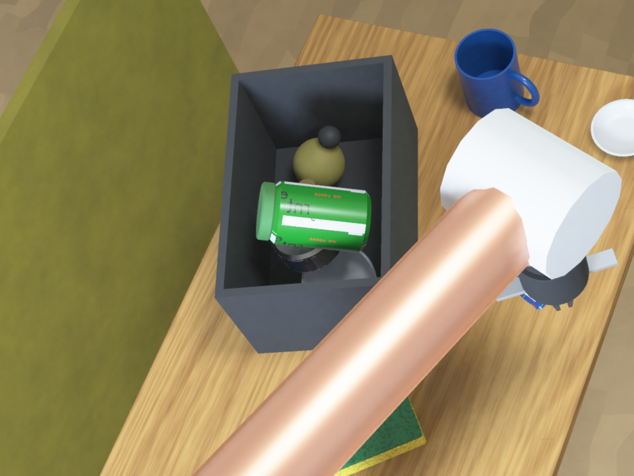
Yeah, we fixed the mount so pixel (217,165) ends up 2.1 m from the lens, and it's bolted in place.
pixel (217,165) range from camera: 2.1 m
